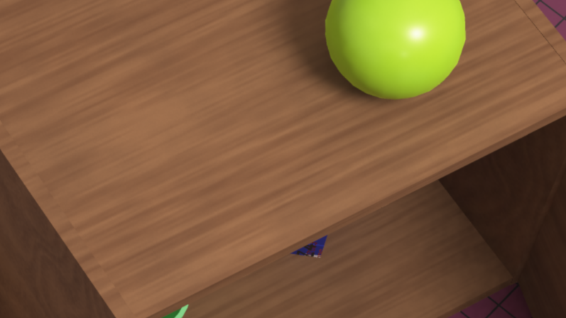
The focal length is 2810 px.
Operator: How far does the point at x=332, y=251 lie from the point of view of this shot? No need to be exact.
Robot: 1.9 m.
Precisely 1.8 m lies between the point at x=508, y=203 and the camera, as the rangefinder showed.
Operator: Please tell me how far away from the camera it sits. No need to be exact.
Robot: 1.8 m.
